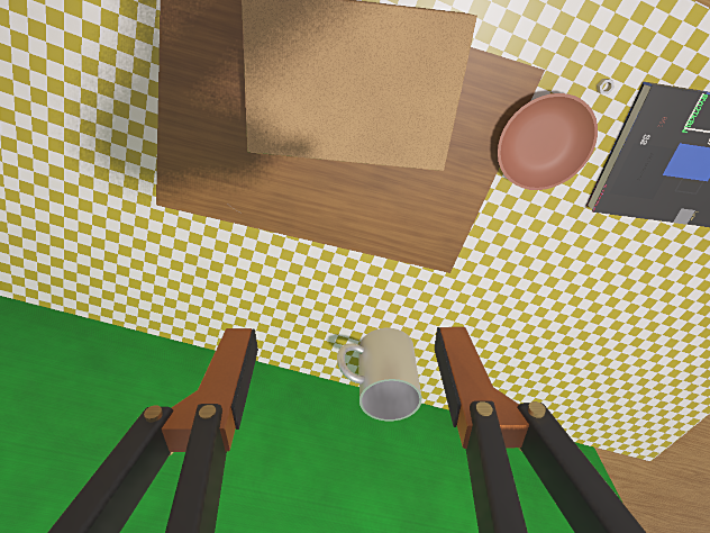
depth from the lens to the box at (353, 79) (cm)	37.9
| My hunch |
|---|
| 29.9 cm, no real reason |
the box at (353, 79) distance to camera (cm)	37.9
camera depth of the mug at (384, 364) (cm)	53.9
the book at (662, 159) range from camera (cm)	45
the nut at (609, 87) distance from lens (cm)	42.4
